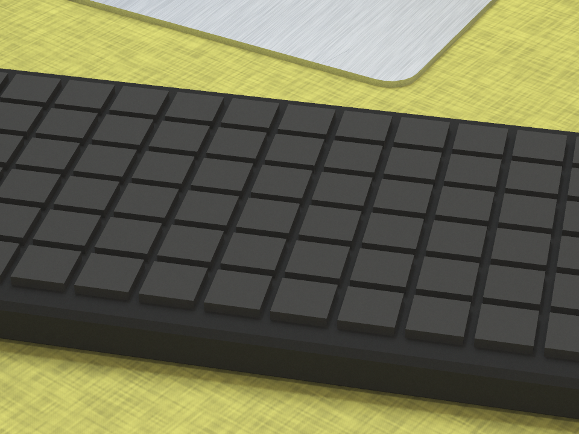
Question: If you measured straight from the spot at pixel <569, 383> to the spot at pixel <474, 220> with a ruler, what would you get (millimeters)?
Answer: about 74 mm

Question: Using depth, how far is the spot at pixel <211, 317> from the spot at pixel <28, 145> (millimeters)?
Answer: about 106 mm

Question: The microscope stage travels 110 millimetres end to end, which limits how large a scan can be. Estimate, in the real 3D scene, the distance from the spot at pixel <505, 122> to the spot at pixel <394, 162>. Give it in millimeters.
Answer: about 69 mm

